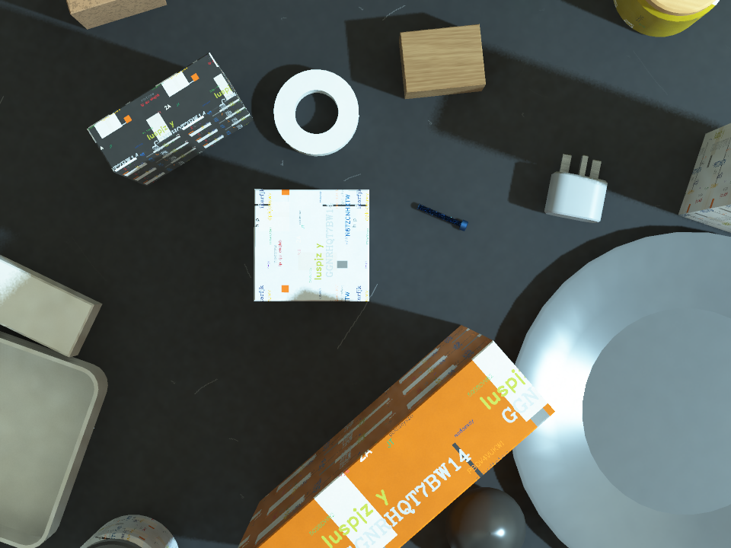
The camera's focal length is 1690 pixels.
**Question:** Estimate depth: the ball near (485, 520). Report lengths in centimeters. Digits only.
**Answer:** 118.7

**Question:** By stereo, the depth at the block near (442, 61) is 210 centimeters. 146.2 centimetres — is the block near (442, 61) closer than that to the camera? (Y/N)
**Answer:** N

